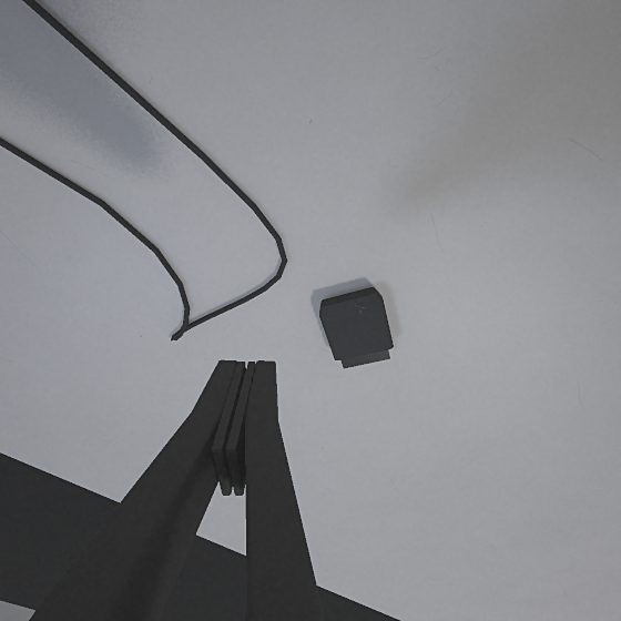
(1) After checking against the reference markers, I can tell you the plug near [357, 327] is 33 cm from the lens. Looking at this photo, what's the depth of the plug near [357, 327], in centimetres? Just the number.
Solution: 33
